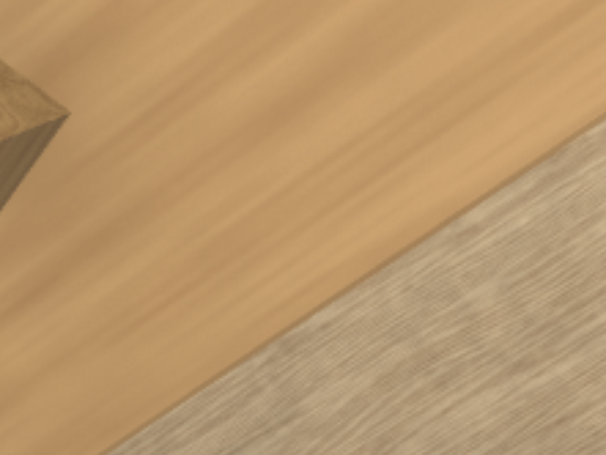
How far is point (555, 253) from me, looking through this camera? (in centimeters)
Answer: 108.9 centimetres
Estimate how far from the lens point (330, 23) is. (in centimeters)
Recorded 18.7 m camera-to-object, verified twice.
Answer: Roughly 18.7 centimetres. The 18.7 m figure must have the wrong number or unit.
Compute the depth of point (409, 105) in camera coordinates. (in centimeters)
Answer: 18.9 centimetres
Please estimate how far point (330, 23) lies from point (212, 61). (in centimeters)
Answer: 2.7 centimetres
